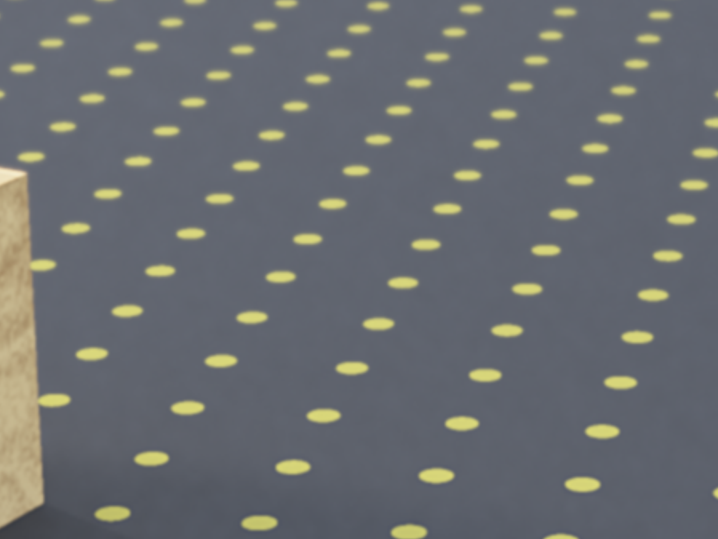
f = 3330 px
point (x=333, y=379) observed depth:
43.4 cm
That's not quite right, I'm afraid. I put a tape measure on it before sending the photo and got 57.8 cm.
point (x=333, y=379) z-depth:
57.8 cm
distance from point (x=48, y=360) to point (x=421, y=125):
16.3 cm
